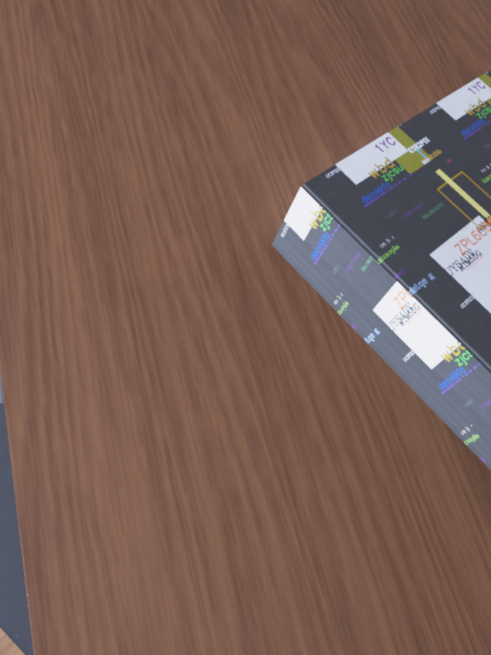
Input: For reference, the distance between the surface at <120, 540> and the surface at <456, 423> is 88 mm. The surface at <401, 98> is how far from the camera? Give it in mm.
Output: 235 mm from the camera.
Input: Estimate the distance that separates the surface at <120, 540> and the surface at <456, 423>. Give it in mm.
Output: Straight line: 88 mm.
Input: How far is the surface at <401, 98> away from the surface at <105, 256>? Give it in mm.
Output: It comes to 126 mm.
